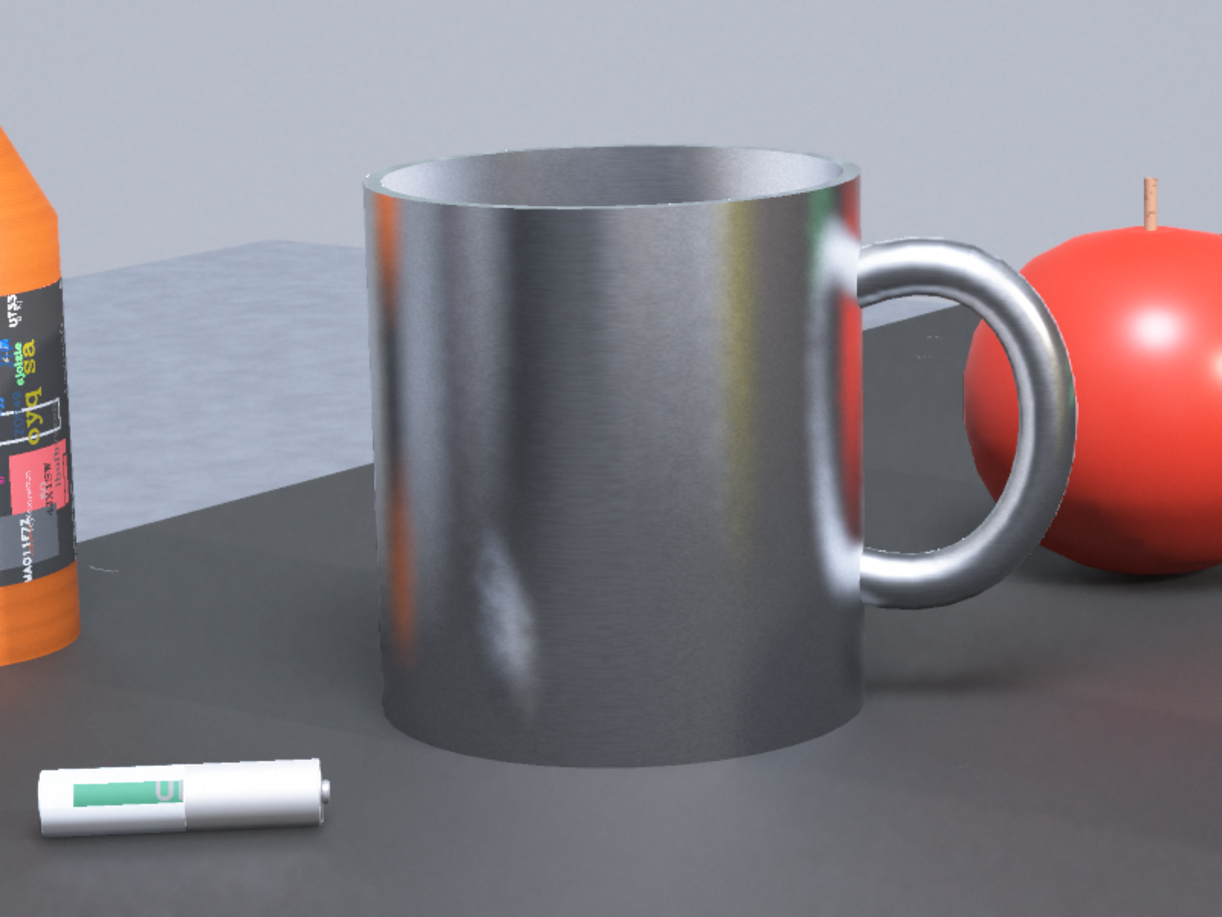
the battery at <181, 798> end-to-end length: 0.045 m
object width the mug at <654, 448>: 0.119 m
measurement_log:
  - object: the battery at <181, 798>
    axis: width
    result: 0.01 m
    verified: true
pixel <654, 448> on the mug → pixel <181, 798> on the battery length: 0.093 m
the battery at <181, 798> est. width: 0.01 m
